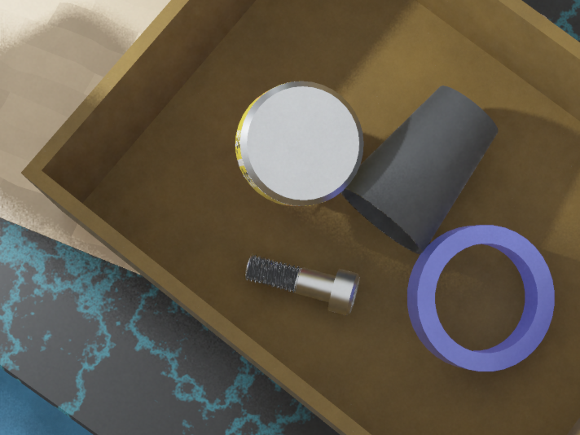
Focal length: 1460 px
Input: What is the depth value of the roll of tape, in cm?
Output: 103
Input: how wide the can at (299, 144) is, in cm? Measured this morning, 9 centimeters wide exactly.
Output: 9
